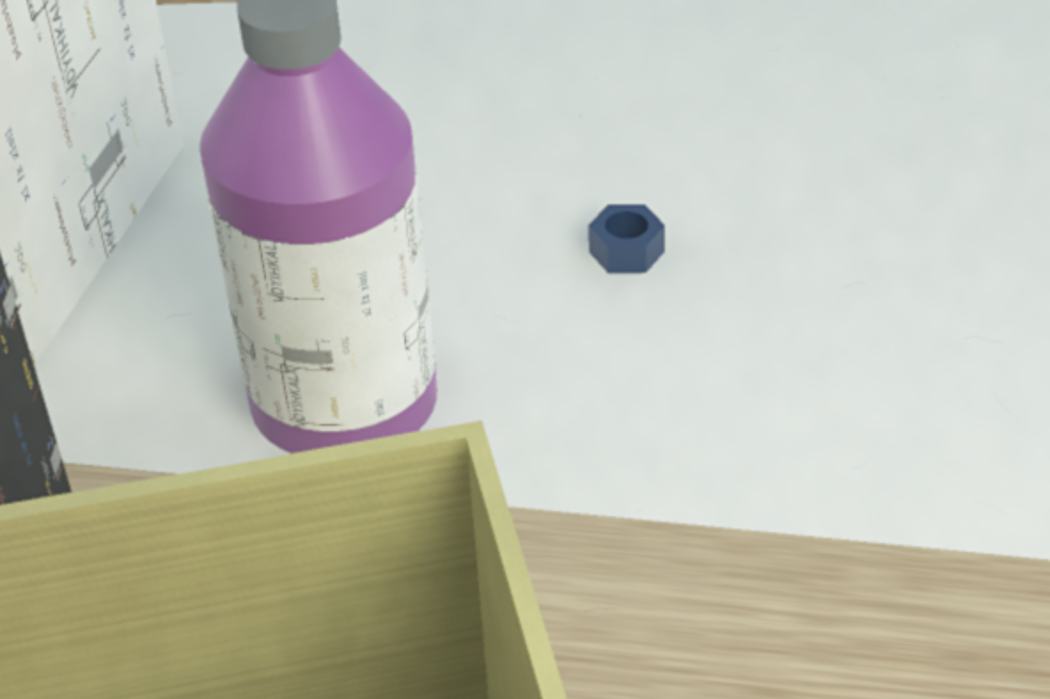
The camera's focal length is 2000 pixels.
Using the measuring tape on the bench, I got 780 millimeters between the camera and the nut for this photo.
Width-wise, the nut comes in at 28 millimeters.
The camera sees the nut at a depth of 780 millimeters.
